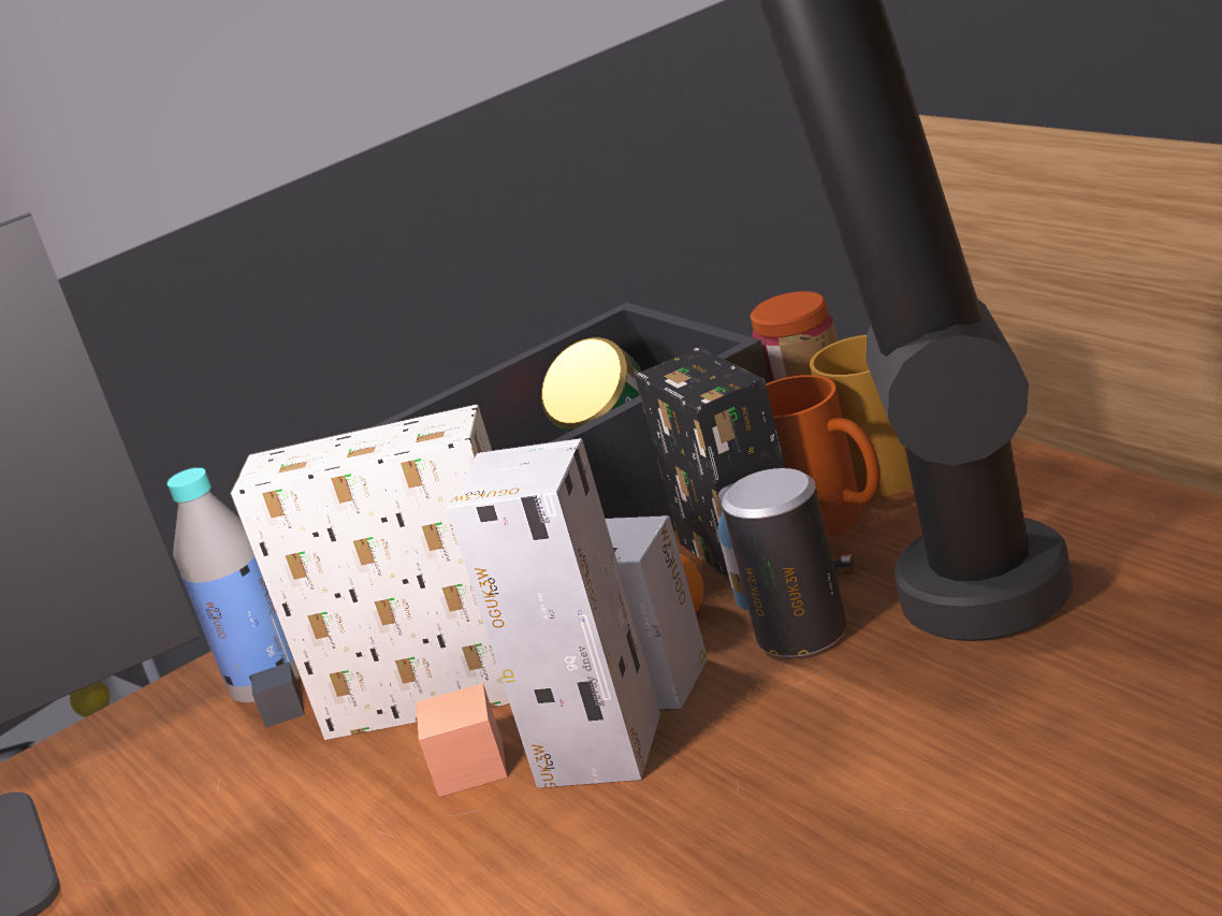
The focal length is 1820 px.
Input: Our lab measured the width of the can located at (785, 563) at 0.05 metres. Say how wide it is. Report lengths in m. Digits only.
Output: 0.05
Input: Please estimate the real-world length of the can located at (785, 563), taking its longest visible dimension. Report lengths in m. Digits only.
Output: 0.11
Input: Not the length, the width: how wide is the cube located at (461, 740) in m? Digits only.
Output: 0.04
